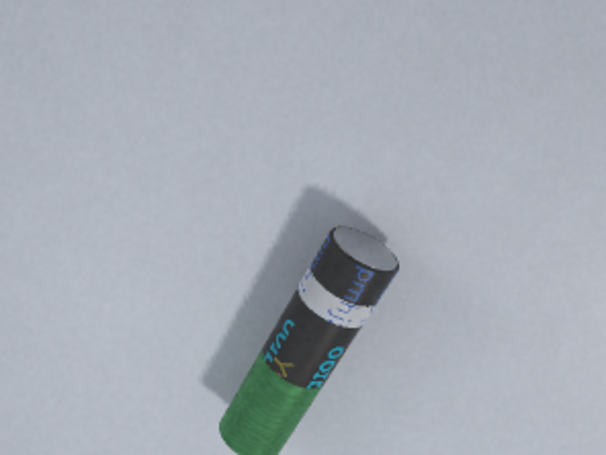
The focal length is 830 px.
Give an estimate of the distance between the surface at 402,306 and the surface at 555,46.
6.9 cm

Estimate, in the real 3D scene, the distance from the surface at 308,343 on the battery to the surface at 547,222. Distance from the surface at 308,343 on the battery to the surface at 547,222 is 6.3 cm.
6.3 cm

